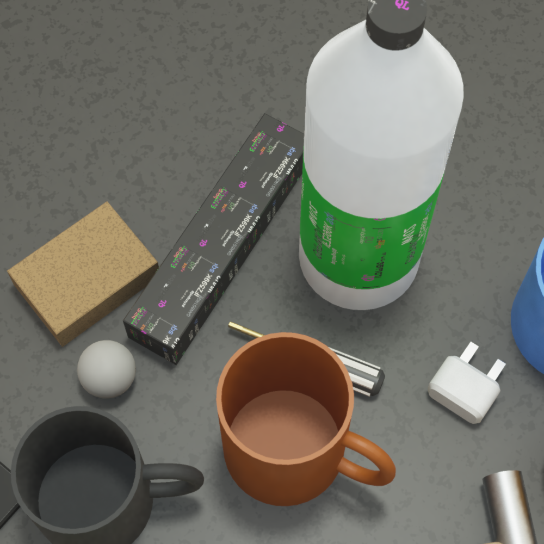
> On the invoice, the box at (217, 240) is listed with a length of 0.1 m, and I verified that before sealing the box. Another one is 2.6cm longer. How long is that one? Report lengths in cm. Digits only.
12.6
